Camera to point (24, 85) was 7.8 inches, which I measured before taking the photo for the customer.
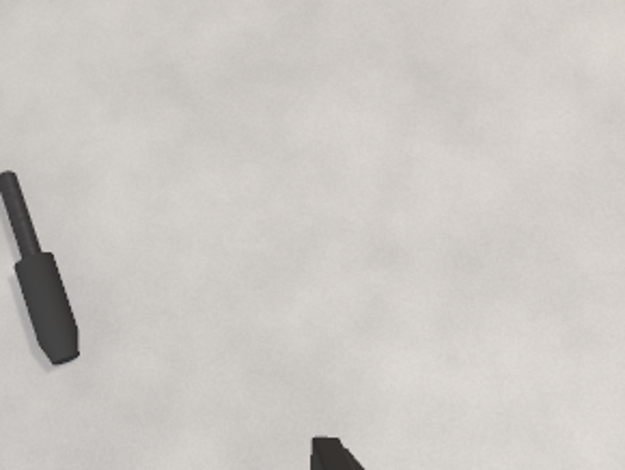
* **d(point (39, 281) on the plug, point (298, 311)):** 2.2 inches
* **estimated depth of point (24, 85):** 7.8 inches
